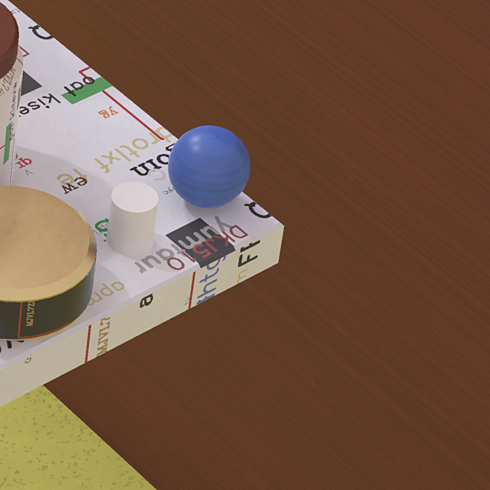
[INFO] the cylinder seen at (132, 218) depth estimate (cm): 152
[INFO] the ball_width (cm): 4
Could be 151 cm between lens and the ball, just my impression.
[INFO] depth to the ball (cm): 154
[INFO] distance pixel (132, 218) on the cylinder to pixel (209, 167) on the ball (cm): 5
